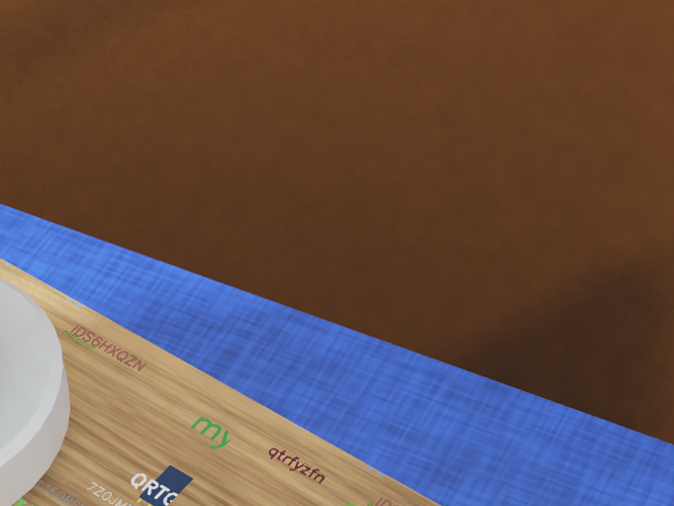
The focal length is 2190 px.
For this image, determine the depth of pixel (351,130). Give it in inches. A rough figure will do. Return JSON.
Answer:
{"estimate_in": 54}
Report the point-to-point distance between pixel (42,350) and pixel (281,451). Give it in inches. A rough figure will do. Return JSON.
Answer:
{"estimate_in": 4}
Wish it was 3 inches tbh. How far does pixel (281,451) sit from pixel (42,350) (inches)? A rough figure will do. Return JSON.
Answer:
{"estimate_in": 4}
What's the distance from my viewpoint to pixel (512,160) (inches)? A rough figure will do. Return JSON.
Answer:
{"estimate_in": 52}
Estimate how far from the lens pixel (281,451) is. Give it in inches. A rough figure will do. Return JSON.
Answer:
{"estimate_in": 37}
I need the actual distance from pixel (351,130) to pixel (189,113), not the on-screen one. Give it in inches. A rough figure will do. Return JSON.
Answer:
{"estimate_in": 5}
